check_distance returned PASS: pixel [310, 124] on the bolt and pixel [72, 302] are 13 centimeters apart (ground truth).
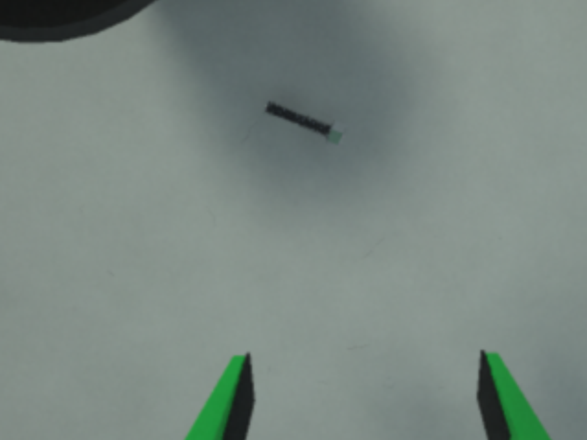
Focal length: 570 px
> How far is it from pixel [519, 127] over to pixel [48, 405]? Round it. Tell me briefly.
Straight line: 24 centimeters.
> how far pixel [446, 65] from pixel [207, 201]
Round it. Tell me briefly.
I get 11 centimeters.
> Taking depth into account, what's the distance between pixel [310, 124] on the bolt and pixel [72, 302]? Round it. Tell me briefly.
13 centimeters, going by the figure you gave.
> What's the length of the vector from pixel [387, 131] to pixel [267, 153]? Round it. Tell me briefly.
5 centimeters
